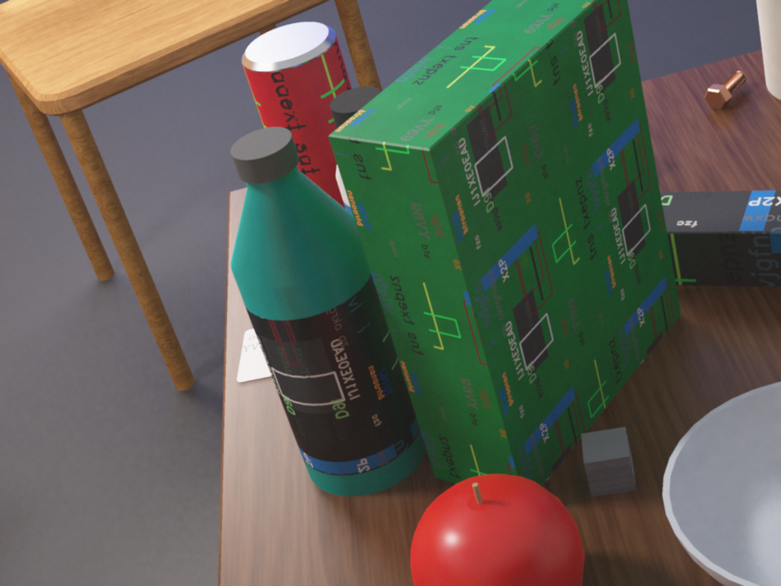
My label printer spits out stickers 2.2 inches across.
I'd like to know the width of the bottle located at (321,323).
About 2.5 inches.
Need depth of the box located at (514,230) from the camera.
About 25.7 inches.
